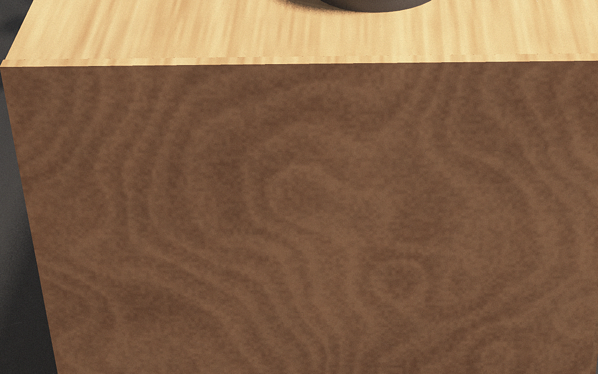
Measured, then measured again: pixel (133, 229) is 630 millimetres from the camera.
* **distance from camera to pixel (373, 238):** 626 millimetres.
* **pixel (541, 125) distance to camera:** 587 millimetres.
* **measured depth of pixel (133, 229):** 630 millimetres.
